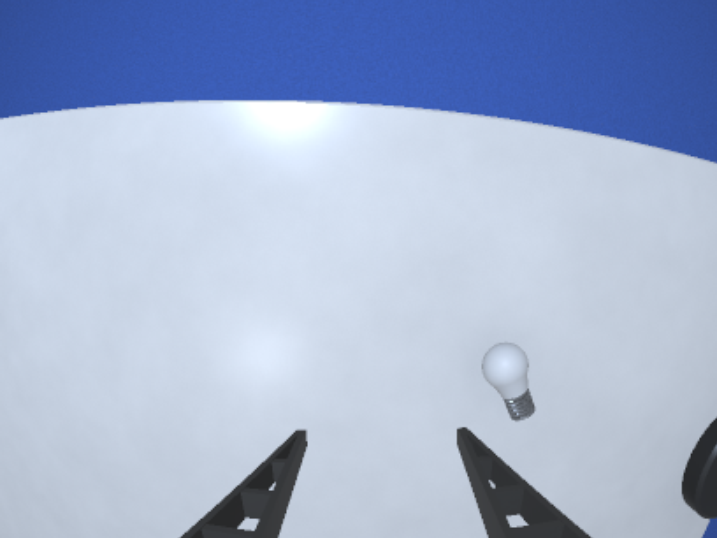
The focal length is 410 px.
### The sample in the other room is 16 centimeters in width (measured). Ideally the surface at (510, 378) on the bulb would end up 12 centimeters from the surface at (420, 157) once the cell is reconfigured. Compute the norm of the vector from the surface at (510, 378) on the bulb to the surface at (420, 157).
Approx. 11.4 centimeters.

